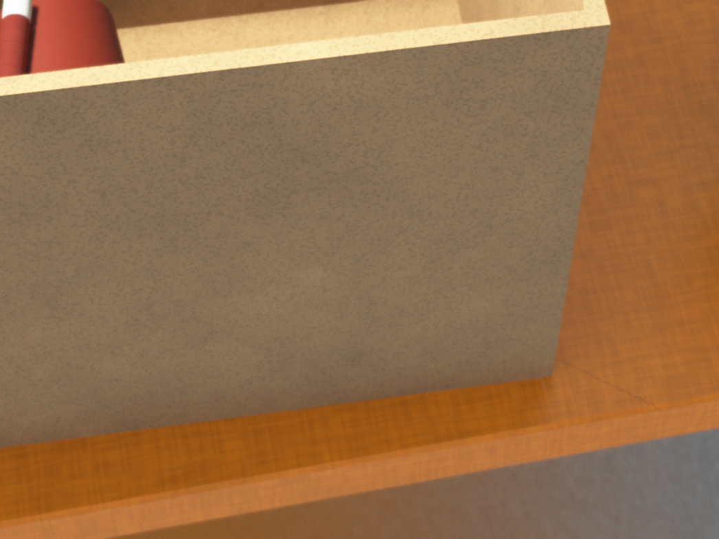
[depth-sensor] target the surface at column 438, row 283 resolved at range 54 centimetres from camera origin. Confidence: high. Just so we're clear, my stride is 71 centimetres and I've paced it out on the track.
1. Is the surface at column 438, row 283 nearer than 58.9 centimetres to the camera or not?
Yes.
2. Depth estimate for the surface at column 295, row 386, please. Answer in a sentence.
The surface at column 295, row 386 is at a depth of 58.2 centimetres.
